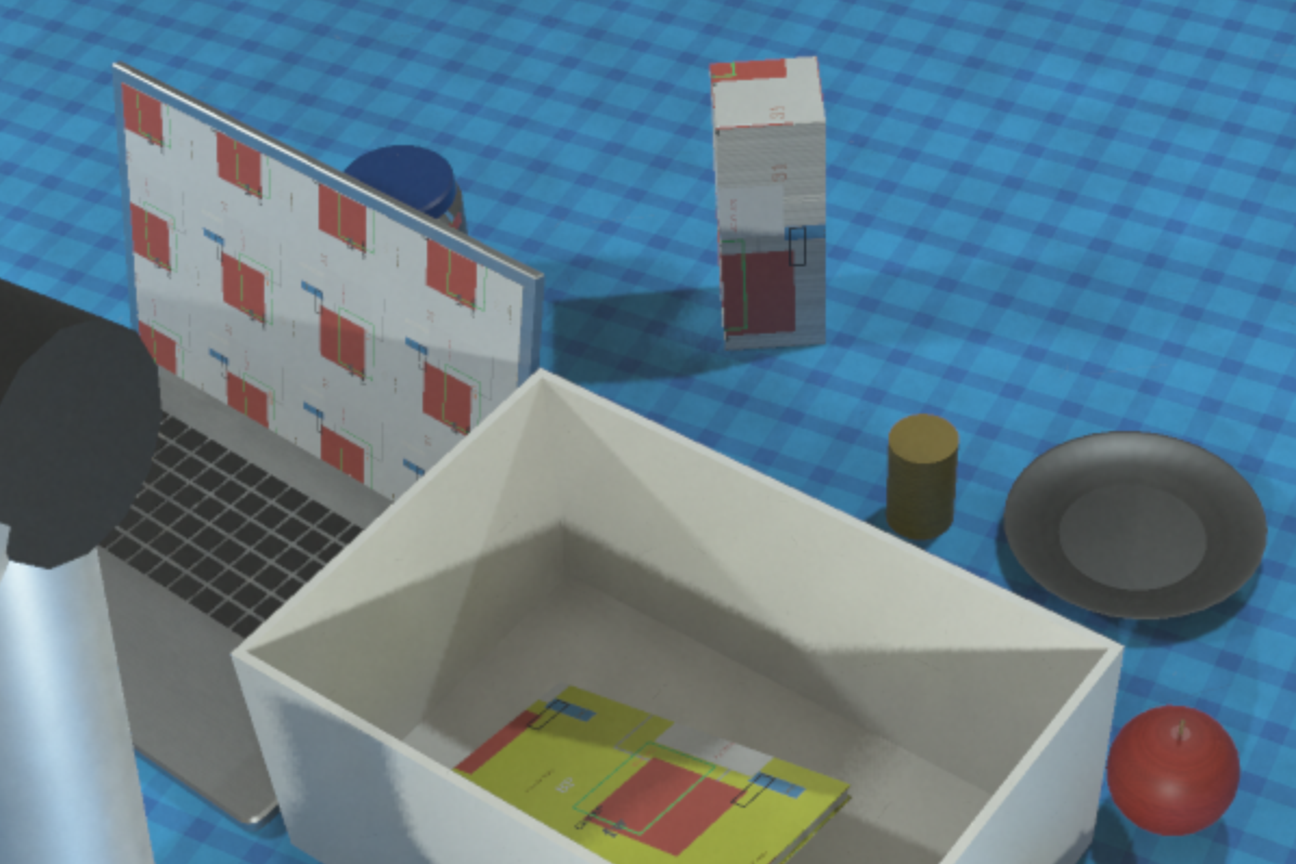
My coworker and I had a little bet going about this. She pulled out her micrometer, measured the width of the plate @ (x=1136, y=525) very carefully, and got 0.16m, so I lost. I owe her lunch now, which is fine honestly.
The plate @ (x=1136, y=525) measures 0.16m across.
